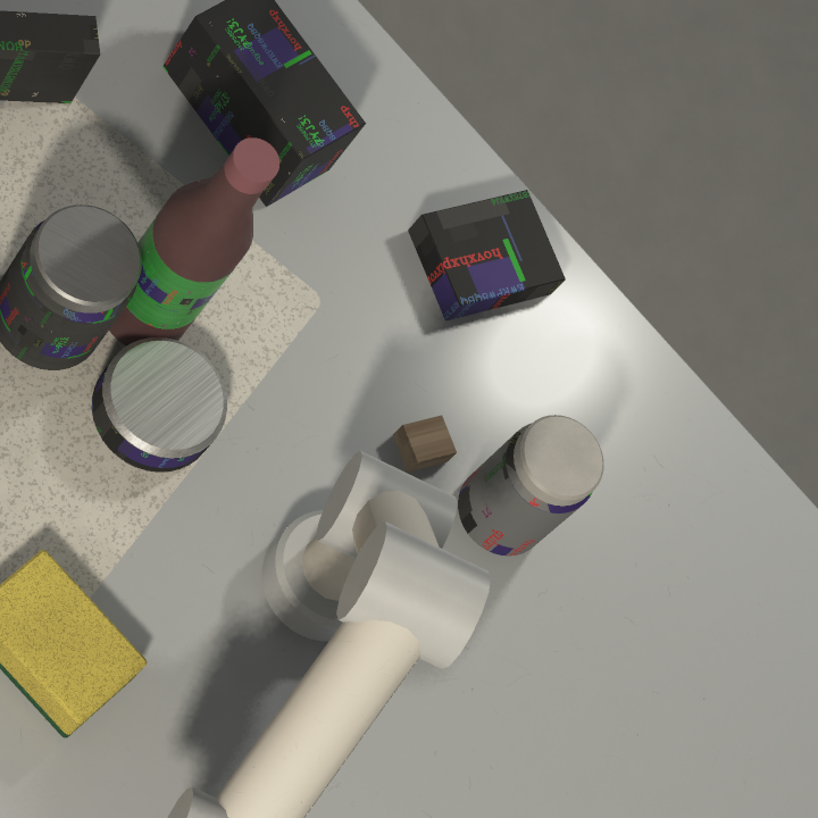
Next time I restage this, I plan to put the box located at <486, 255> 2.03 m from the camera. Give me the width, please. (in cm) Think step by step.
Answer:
Distance: about 227.0 cm
Endpoints: (424, 270), (547, 238)
Apparent span = sqrt((547 - 424)^2 + (270 - 238)^2) = 127 px
Focal length: about 3260 px
True span = distance * apparent span / focal length = 227.0 * 127 / 3260 = 8.8 cm
